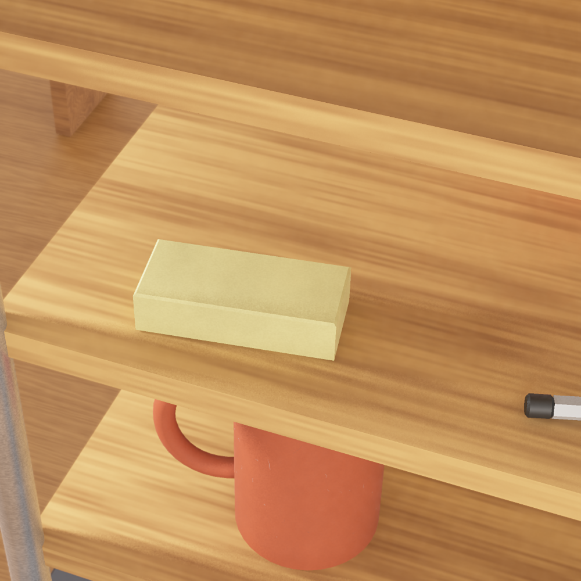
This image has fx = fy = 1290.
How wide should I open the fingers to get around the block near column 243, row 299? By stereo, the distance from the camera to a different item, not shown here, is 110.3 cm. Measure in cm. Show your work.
Distance ≈ 48.5 cm
Endpoints: (233, 345), (248, 252)
Apparent size = √((248 - 233)² + (345 - 252)²) = 94 px
Real size = distance × apparent size / focal length = 48.5 × 94 / 1290 = 3.5 cm
